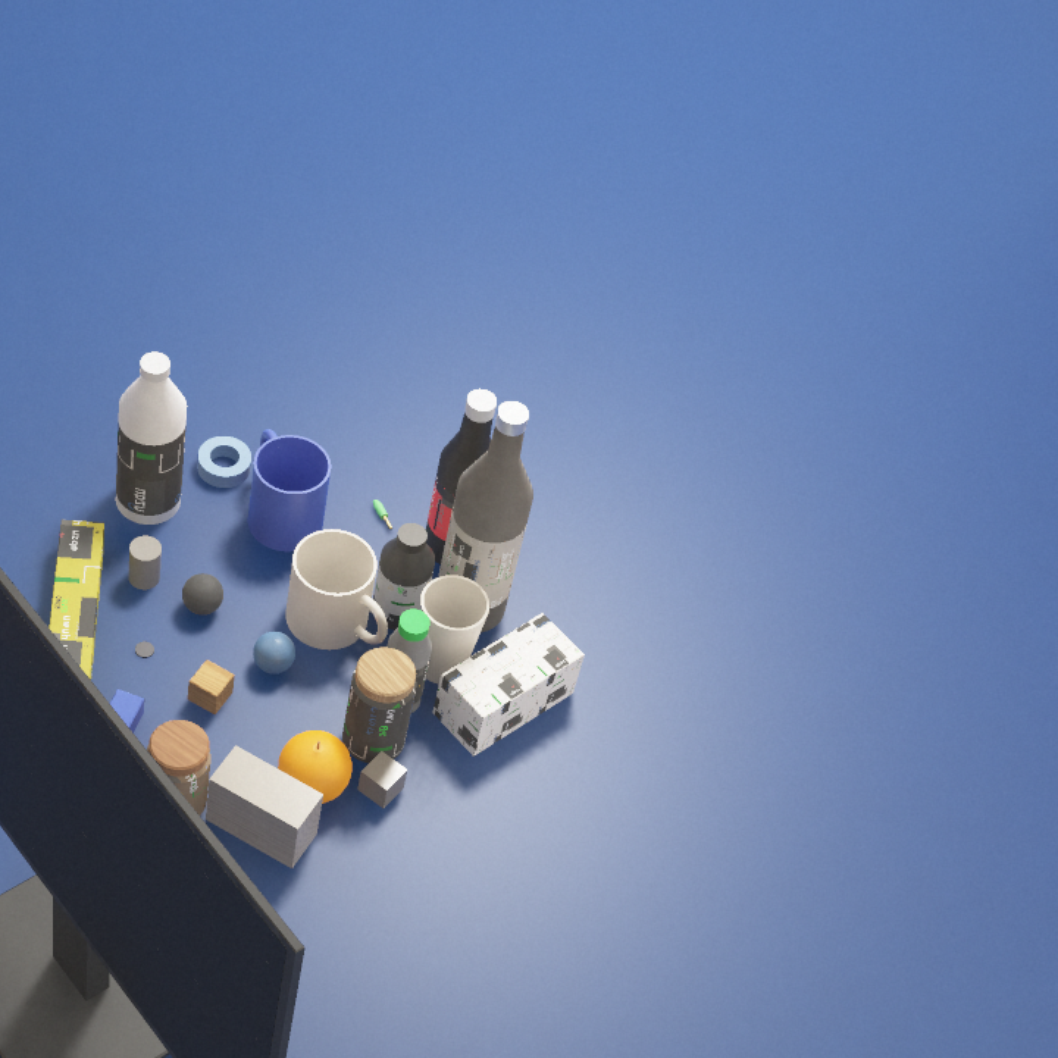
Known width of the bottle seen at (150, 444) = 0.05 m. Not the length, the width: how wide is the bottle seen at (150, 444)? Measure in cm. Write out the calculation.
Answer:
True size ≈ 5.0 cm (given)
So the width is 5.0 cm.
